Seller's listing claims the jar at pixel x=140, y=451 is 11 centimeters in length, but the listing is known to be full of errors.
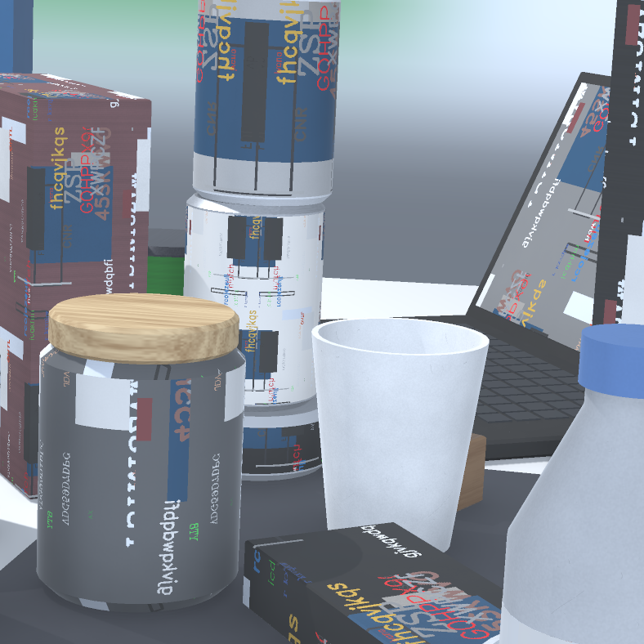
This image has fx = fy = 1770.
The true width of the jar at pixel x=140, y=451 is 8.4 centimeters.
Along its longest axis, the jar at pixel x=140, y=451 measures 13.7 centimeters.
